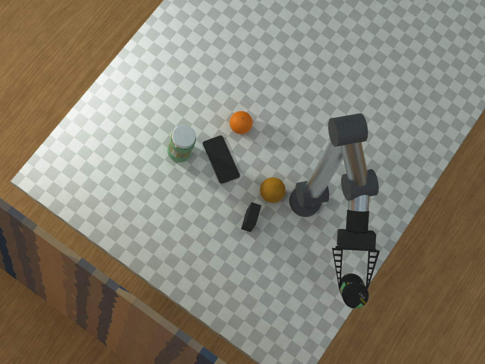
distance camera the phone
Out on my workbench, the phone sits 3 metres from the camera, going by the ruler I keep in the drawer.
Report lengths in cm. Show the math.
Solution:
Depth = 300.0 cm (as stated)
Answer: 300.0 cm
